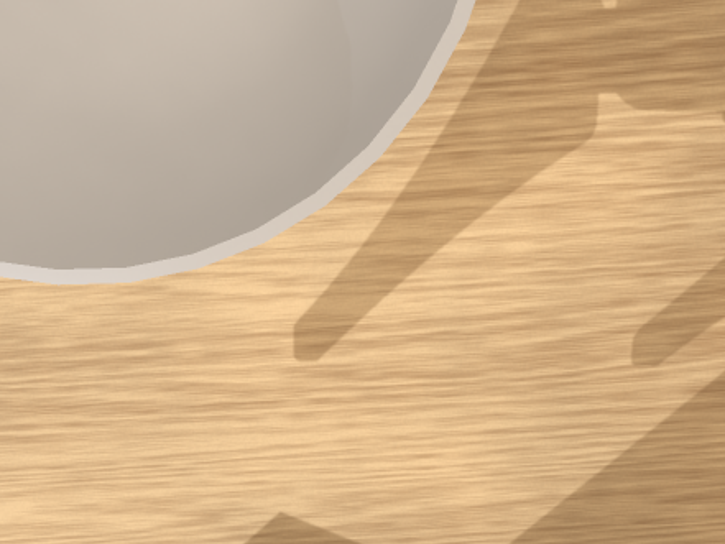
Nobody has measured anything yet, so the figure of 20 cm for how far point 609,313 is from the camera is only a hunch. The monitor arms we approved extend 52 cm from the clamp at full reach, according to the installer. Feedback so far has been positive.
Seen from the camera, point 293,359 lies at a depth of 20 cm.
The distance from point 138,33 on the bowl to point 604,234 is 13 cm.
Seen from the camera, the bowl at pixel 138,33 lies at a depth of 17 cm.
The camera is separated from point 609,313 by 19 cm.
